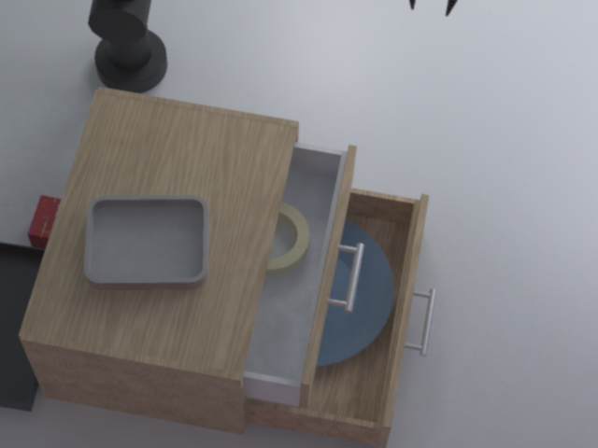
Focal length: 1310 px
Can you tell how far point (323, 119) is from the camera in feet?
7 feet
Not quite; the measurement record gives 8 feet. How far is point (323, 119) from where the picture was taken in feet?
8 feet
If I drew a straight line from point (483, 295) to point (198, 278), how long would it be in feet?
1.8 feet
